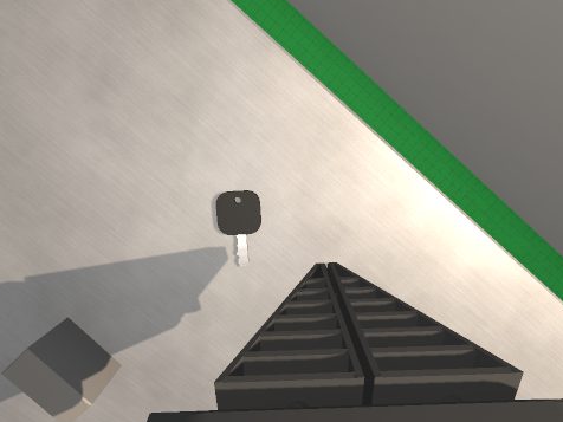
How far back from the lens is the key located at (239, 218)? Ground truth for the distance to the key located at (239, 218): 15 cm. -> 15 cm
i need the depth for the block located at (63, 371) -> approx. 14.2 cm
